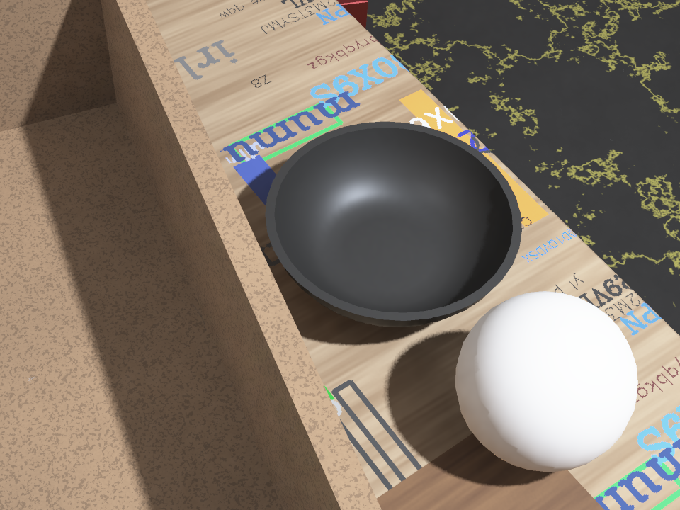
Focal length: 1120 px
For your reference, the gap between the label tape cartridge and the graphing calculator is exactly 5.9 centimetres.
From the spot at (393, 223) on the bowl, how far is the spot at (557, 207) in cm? 116.1 cm
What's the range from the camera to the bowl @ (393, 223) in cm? 39.5 cm
